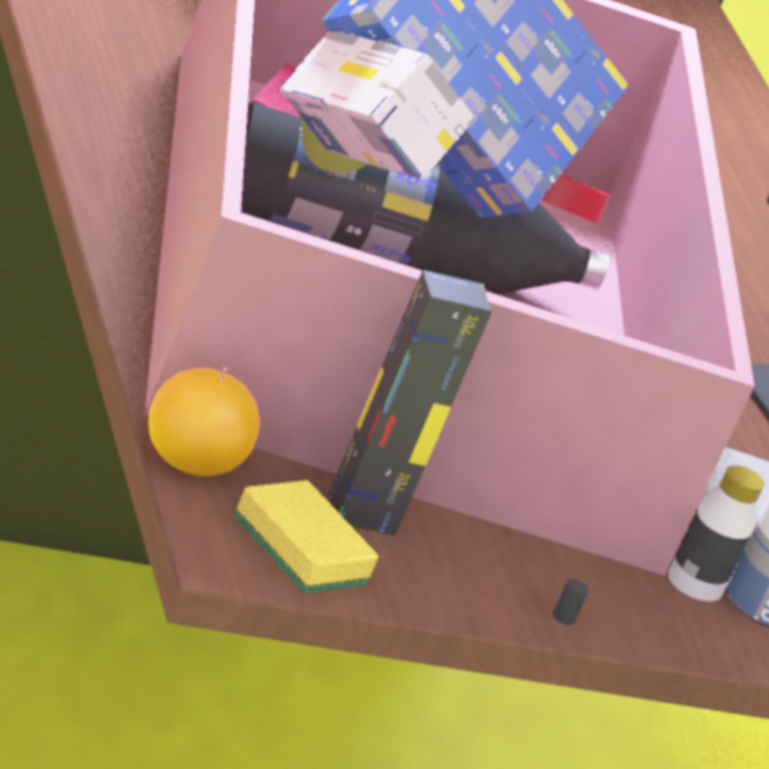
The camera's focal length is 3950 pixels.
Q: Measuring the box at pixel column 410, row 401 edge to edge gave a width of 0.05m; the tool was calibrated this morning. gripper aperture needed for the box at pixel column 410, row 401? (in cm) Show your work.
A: Physical size = 5.0 cm (given)
Answer: 5.0 cm
